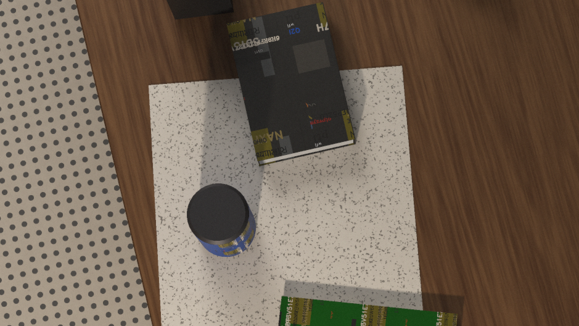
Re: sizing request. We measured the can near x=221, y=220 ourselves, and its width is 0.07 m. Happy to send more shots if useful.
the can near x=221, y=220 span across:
0.07 m
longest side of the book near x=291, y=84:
0.19 m
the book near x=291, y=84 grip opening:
0.12 m
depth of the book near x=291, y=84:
1.73 m
